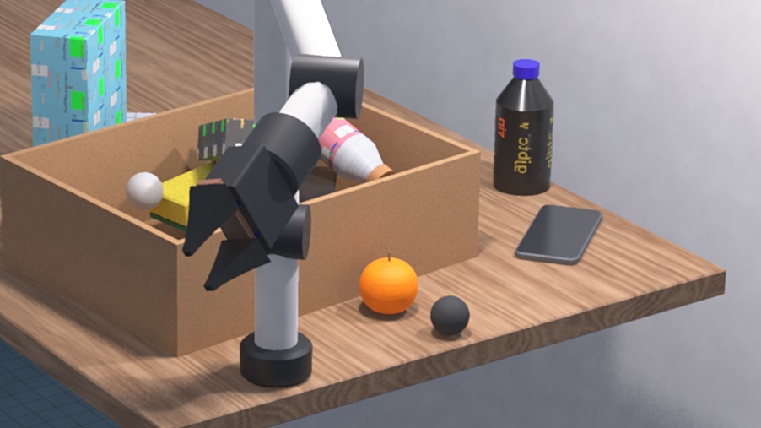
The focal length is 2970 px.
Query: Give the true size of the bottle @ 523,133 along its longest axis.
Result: Roughly 0.15m.
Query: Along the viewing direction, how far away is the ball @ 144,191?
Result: Roughly 3.09m.
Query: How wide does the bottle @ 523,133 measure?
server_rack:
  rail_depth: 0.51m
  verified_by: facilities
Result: Roughly 0.06m.
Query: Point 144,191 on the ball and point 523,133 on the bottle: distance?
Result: Roughly 0.45m.
